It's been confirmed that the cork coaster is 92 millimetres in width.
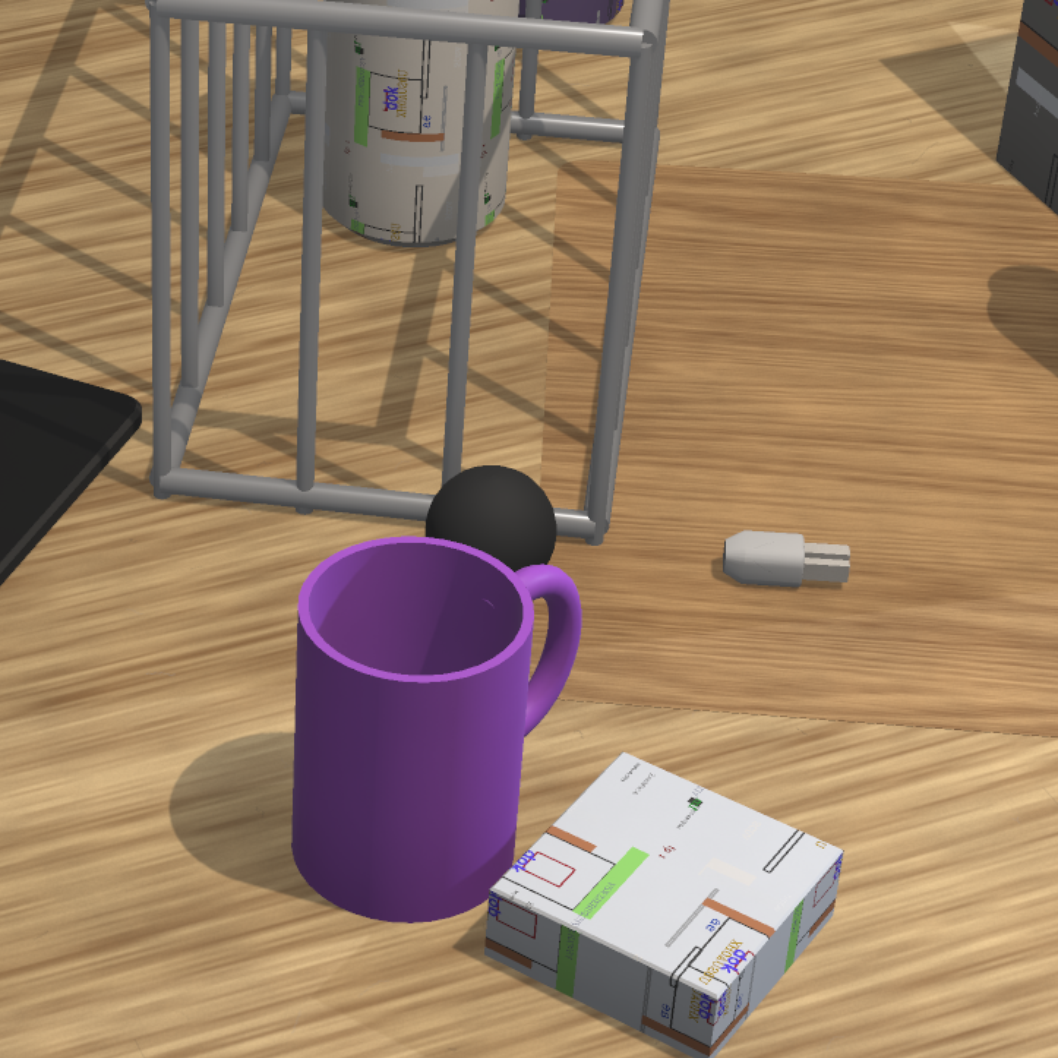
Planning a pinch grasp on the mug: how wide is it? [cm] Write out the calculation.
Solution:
Depth ~ 91.7 cm
Endpoints: (295, 701), (521, 756)
Apparent size = sqrt((521 - 295)**2 + (756 - 701)**2) = 233 px
Focal length ~ 3230 px
True size = depth * apparent size / focal length = 91.7 * 233 / 3230 = 6.6 cm
